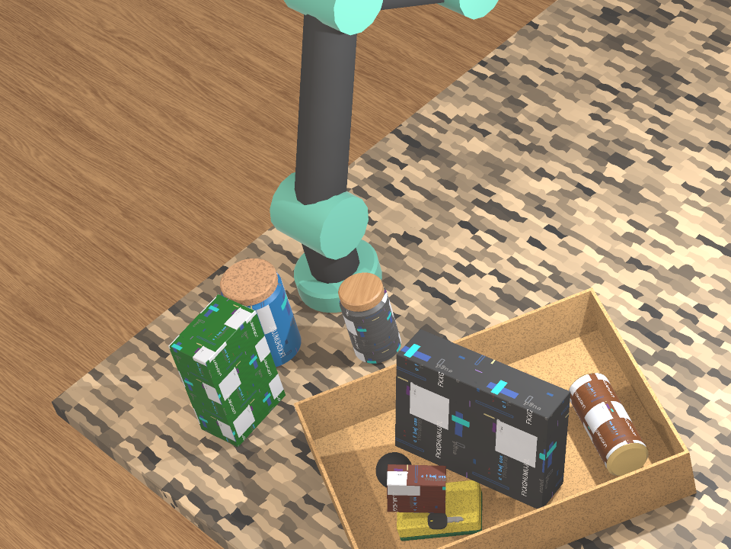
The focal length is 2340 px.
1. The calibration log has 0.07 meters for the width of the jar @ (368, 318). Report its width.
0.07 meters
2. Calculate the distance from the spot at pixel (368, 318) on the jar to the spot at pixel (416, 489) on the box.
roughly 0.34 meters
